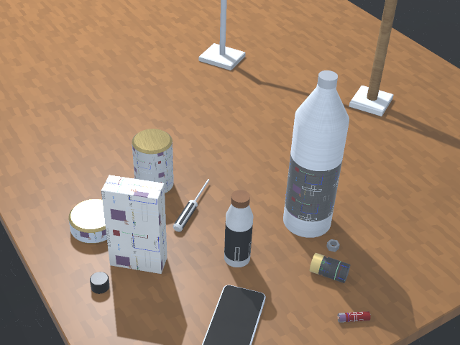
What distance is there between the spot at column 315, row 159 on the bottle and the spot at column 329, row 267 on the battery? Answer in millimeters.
About 181 mm.
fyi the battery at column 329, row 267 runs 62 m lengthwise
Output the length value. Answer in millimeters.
62 m can't be right. It looks like about 62 mm.
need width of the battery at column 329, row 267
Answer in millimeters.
My estimate is 32 mm.
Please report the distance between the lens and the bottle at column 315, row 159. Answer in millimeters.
The camera is 1099 mm from the bottle at column 315, row 159.
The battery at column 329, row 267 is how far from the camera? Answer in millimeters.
Somewhere near 1120 mm.
